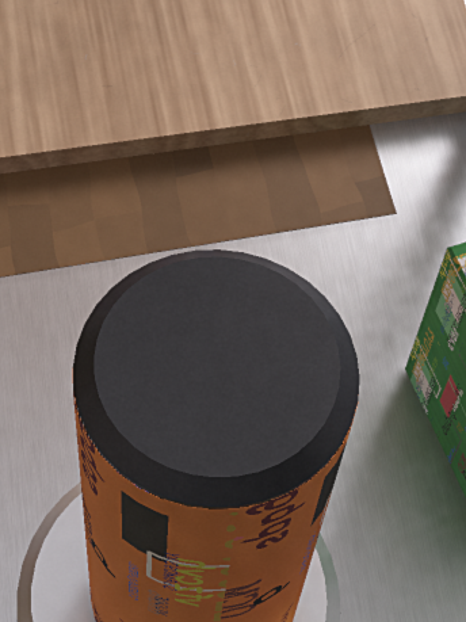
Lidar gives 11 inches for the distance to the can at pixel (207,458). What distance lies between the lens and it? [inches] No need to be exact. 11 inches
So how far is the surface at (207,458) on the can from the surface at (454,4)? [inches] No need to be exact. 14 inches
